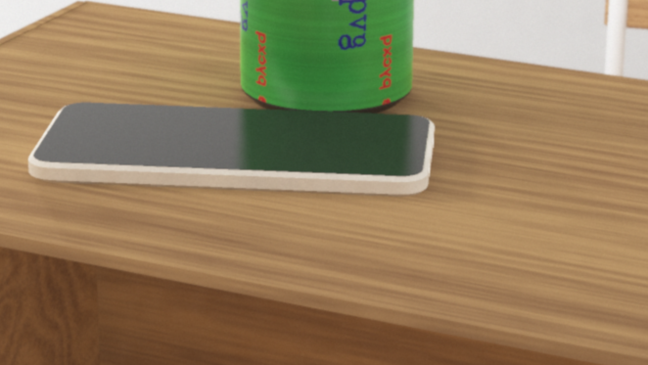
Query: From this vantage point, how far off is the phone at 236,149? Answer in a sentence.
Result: I'd say 81.1 cm.
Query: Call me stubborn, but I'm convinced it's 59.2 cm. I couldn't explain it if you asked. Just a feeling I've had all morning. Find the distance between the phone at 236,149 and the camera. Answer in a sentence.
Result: It's 81.1 cm away.
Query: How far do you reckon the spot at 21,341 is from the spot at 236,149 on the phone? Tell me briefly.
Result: Approximately 25.6 cm.
